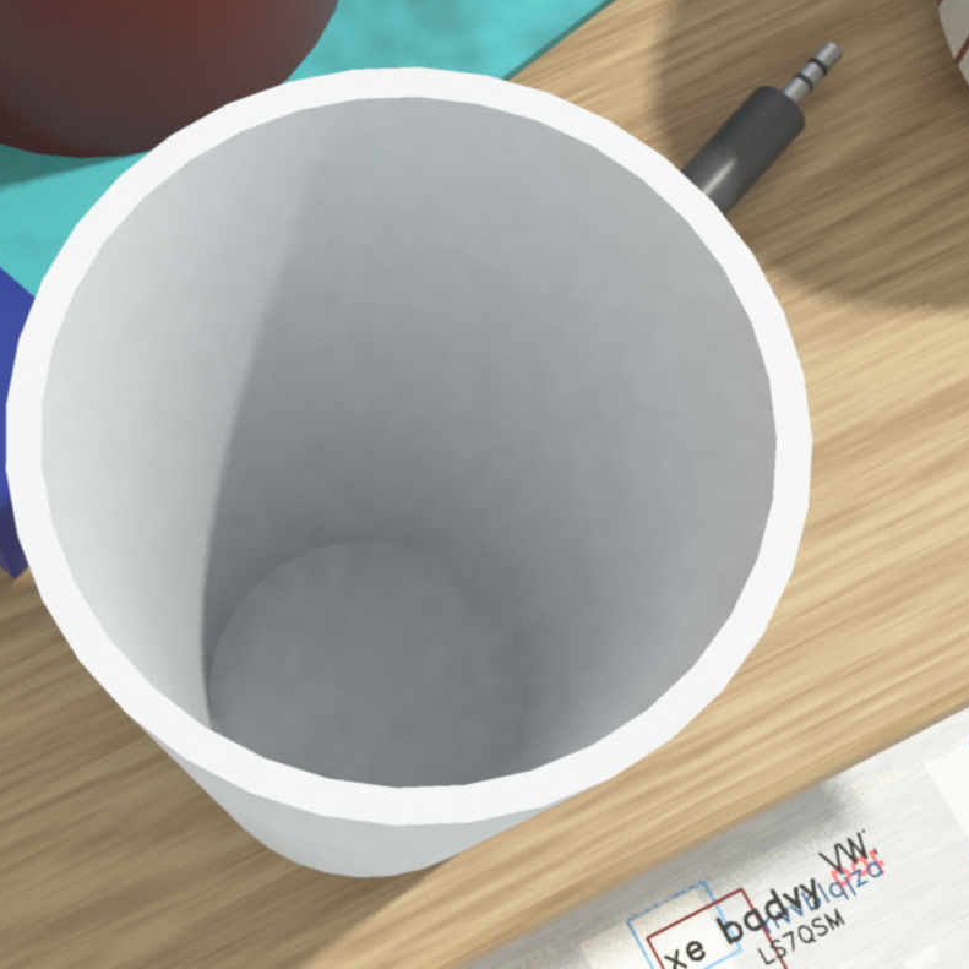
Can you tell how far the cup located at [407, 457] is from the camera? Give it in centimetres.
It's roughly 25.5 centimetres from the lens.
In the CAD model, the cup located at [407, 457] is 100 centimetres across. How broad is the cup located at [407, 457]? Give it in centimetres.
Roughly 6.9 centimetres. The 100 centimetres figure must have the wrong number or unit.
